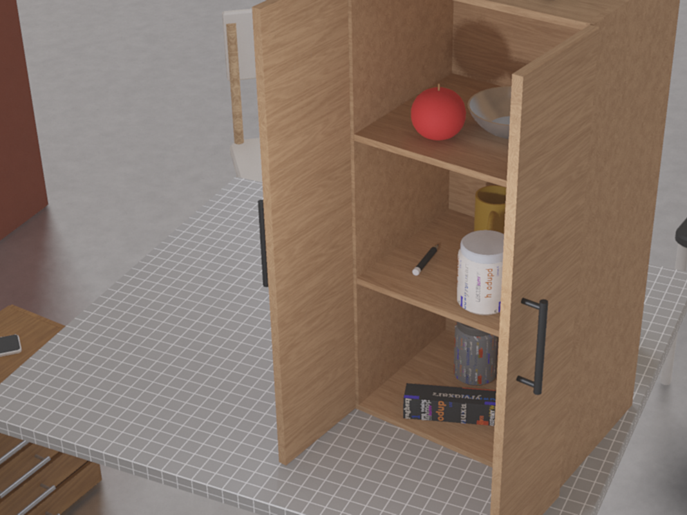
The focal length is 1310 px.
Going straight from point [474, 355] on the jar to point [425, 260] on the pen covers 21 cm.
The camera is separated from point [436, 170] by 213 cm.
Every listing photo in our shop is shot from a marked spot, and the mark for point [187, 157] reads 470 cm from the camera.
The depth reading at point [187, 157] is 470 cm.
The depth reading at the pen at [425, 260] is 204 cm.
